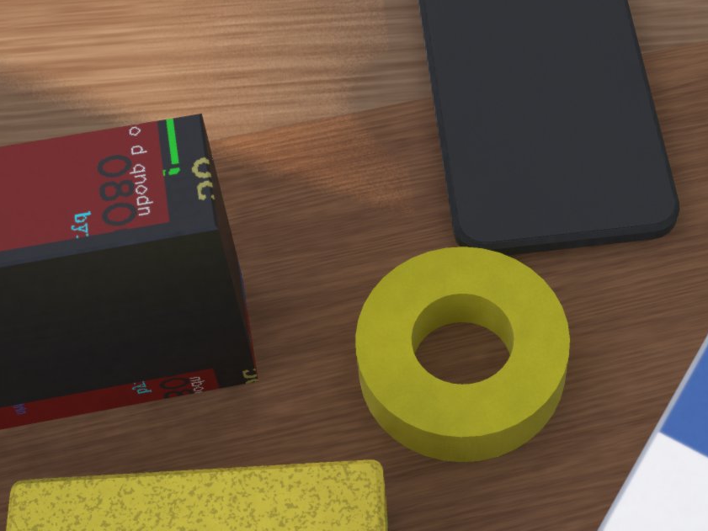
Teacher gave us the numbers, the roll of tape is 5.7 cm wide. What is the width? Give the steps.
Actual span: about 5.7 cm (given)
So the width is 5.7 cm.
